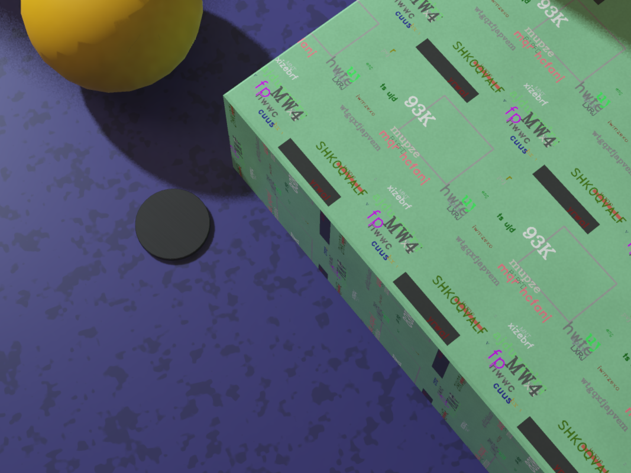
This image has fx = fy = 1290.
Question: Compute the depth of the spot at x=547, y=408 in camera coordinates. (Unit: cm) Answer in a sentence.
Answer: The range from the camera to the spot at x=547, y=408 is 35.4 cm.

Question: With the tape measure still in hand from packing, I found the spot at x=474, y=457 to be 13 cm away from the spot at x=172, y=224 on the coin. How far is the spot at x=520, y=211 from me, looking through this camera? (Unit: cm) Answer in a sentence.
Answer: The distance from the camera to the spot at x=520, y=211 is 38.9 cm.

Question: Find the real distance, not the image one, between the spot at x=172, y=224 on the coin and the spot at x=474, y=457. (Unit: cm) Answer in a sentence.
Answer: Taking depth into account, the spot at x=172, y=224 on the coin and the spot at x=474, y=457 are 13 cm apart.

